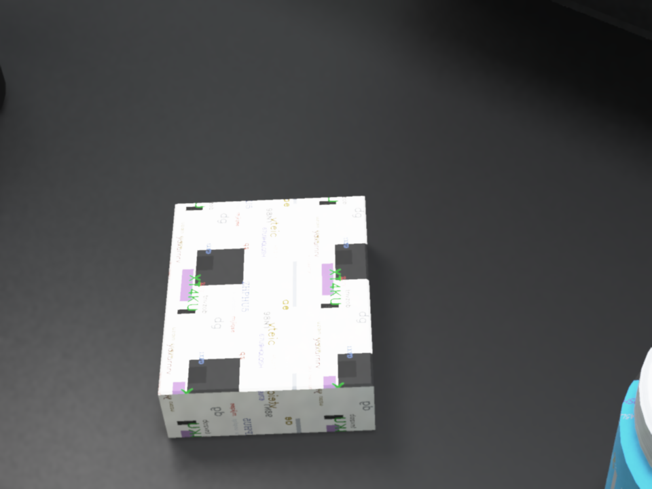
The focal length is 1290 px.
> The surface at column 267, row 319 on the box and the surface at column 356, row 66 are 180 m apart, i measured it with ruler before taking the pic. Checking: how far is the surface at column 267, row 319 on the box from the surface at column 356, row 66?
Roughly 176 millimetres. The 180 m figure must have the wrong number or unit.
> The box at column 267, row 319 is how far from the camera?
458 millimetres
